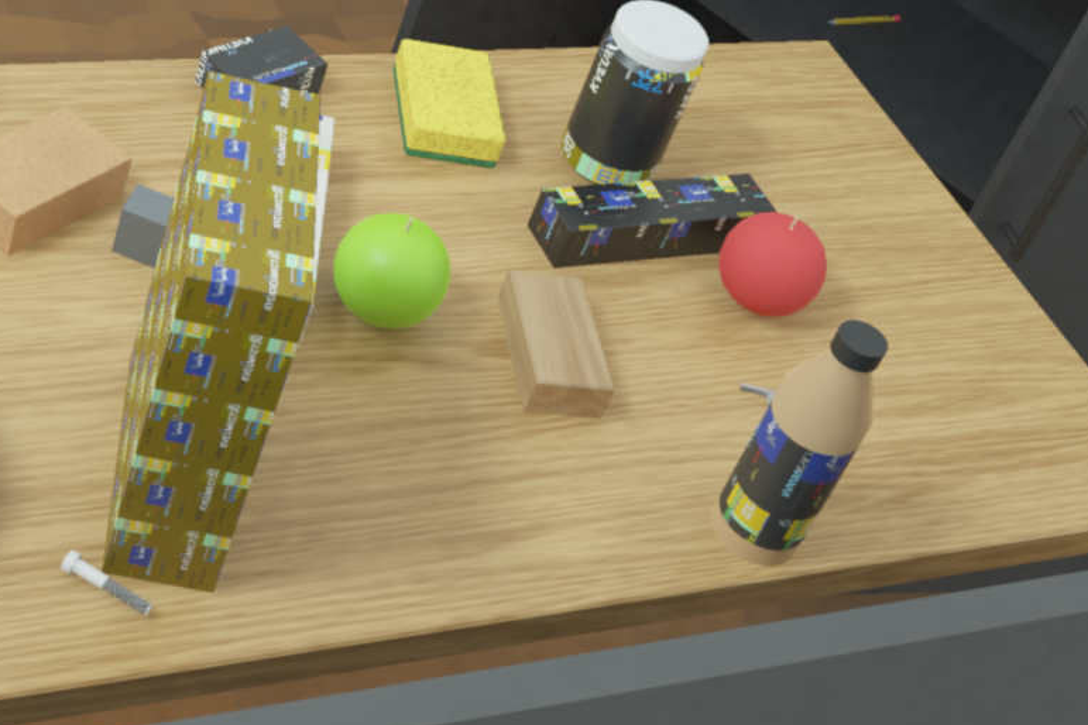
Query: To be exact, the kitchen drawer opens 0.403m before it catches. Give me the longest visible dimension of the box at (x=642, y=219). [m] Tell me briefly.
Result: 0.183m or so.
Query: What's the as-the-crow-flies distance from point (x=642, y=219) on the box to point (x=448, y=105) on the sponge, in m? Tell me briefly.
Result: Around 0.166m.
